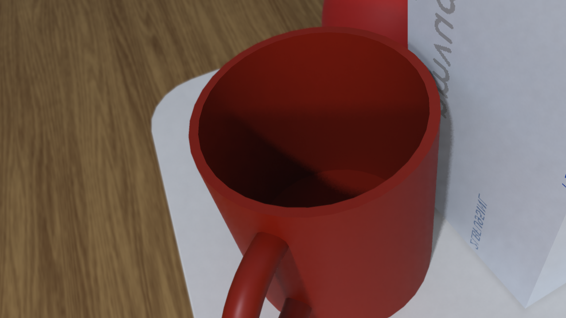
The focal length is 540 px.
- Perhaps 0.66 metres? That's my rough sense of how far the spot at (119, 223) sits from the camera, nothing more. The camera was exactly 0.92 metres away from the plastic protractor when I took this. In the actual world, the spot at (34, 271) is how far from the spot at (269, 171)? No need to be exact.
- approximately 0.51 metres
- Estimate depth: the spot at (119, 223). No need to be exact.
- approximately 0.65 metres
